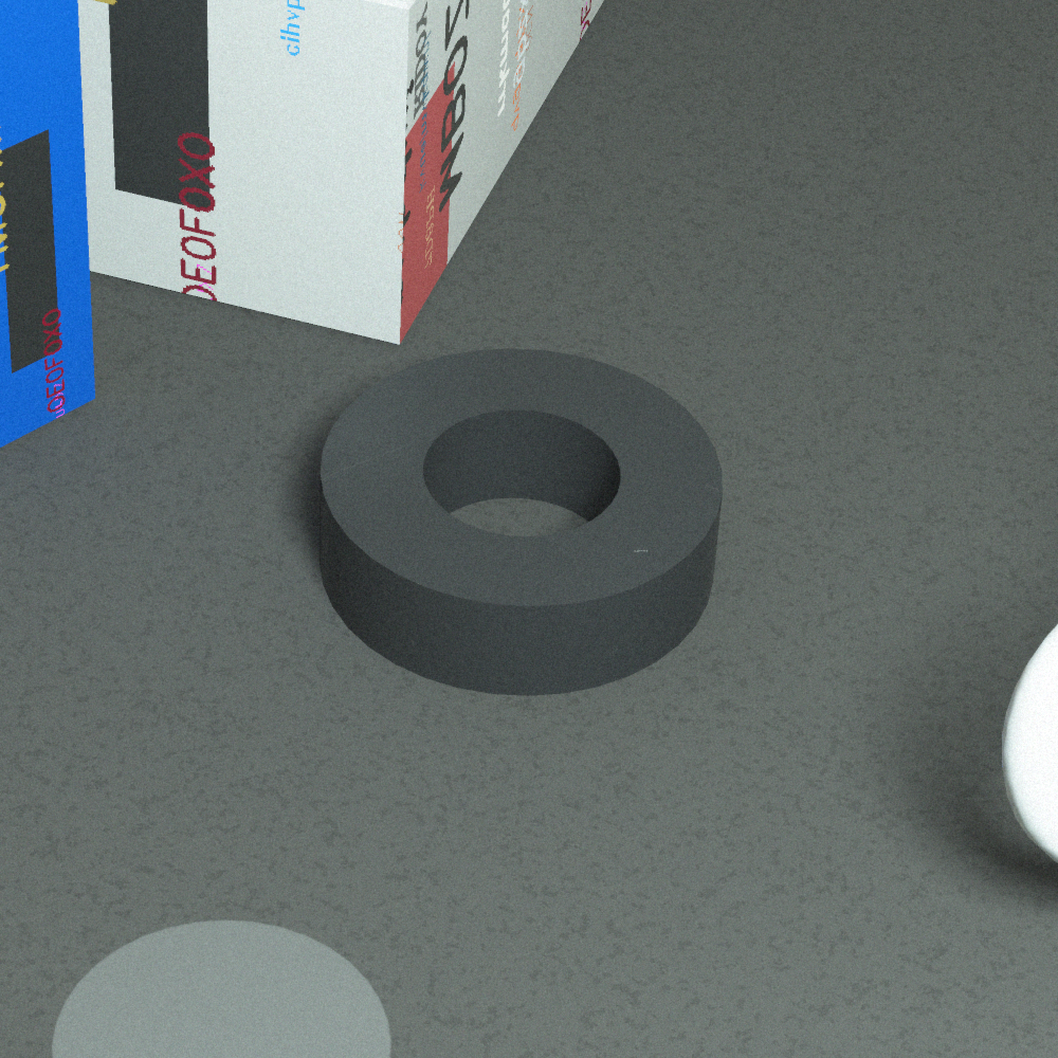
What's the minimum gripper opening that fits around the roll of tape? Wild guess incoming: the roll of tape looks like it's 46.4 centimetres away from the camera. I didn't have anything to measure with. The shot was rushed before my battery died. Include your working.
Depth ≈ 56.0 cm
Endpoints: (320, 511), (717, 532)
Span in pixels = √((717 − 320)² + (532 − 511)²) = 398 px
Focal length ≈ 3510 px
True span = depth × span in pixels / focal length = 56.0 × 398 / 3510 = 6.3 cm
